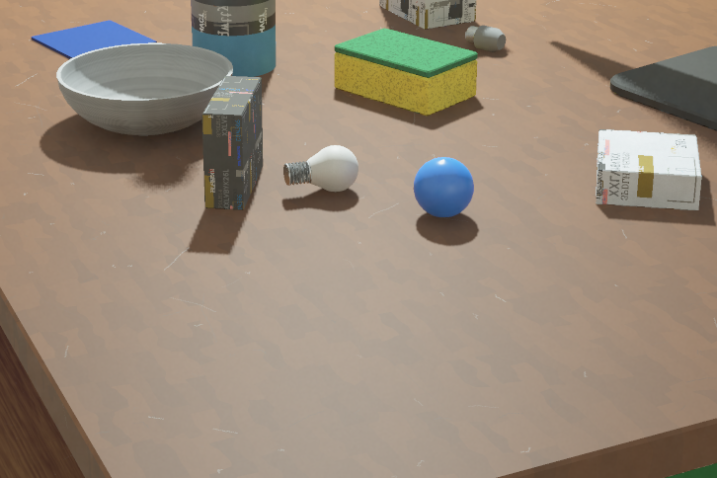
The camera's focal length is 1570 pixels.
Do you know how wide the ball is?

roughly 4.1 centimeters

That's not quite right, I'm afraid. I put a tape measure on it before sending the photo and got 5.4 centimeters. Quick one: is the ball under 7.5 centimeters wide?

yes

